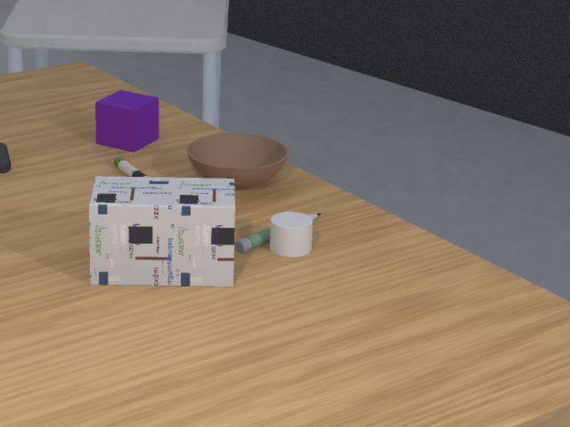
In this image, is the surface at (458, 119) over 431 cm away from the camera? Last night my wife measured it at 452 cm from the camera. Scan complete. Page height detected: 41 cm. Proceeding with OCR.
yes
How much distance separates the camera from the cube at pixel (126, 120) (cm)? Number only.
179
